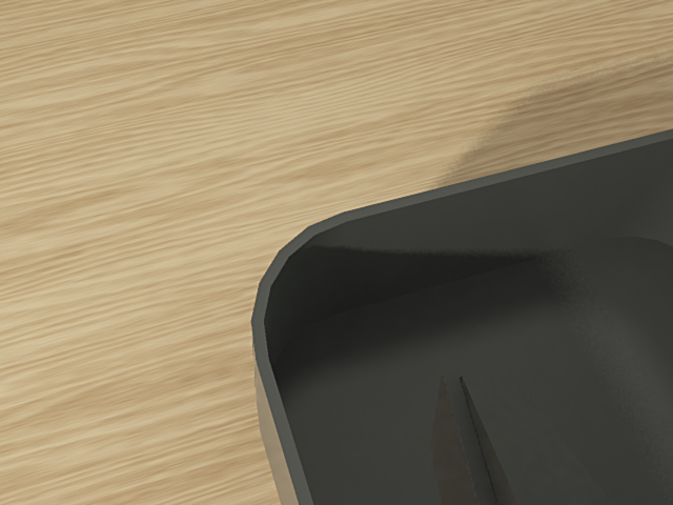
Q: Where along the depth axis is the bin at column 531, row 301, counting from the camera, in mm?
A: Around 307 millimeters
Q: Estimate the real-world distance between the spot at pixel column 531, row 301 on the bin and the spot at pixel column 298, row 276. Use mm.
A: Around 118 millimeters
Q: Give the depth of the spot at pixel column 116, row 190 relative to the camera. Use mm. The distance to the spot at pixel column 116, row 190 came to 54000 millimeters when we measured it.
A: Roughly 321 millimeters. The 54000 millimeters figure must have the wrong number or unit.
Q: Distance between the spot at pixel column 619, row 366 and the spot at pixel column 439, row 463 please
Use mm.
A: Around 228 millimeters
